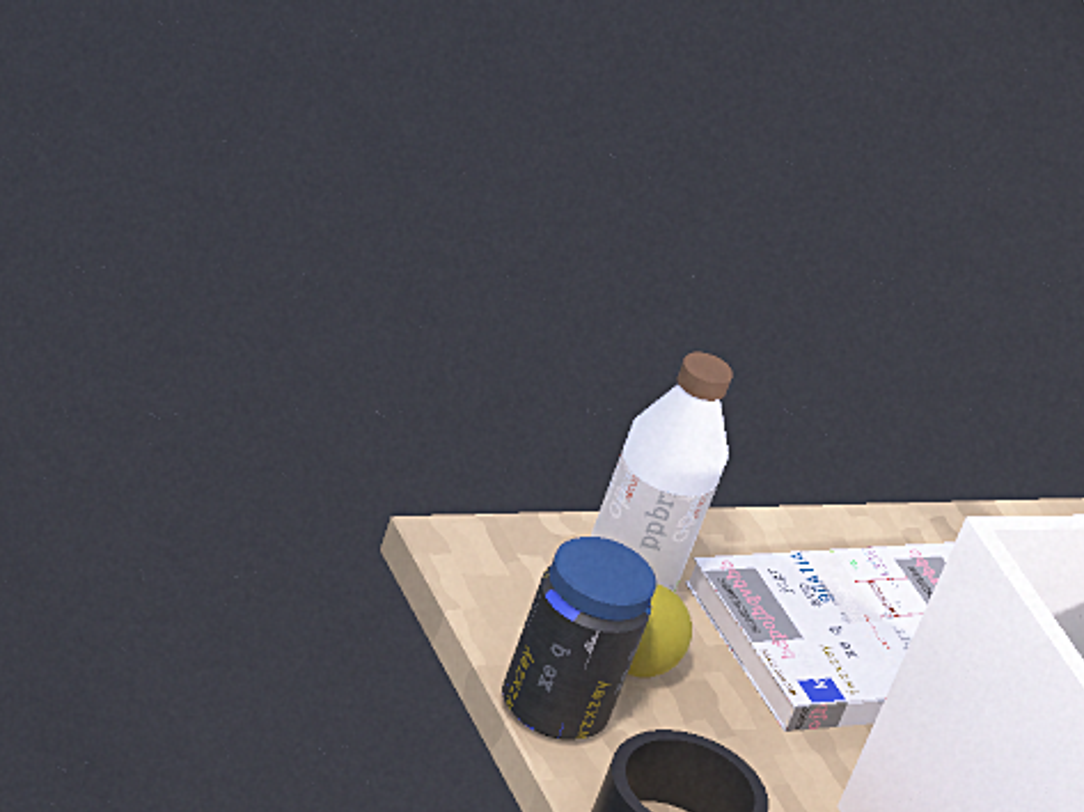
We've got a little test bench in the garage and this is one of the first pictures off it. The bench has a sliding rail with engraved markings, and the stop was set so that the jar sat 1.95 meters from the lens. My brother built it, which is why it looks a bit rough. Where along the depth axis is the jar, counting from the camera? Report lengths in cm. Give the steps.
Distance from the camera ≈ 195.0 cm (as stated)
So the depth is 195.0 cm.
